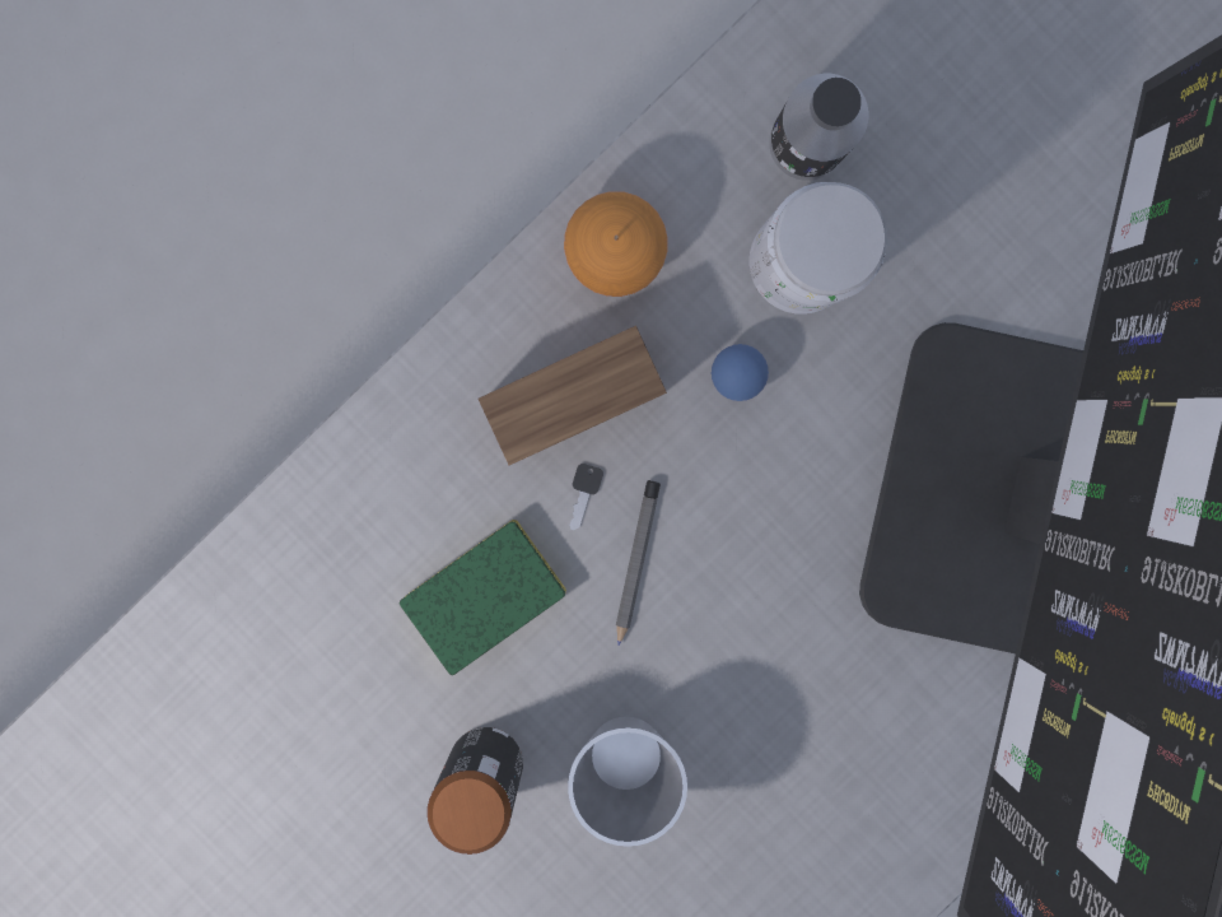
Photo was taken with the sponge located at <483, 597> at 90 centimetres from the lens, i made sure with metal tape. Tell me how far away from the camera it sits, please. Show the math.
Distance from the camera ≈ 90.0 cm (your figure)
No estimate is needed, so the answer is 90.0 cm.
